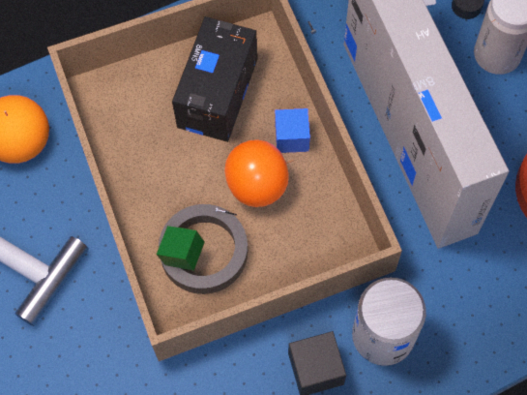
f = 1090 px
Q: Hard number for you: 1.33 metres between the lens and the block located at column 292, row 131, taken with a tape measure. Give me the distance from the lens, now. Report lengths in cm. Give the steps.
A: Depth ≈ 133.0 cm (as stated)
There's nothing to calculate: the depth is 133.0 cm.
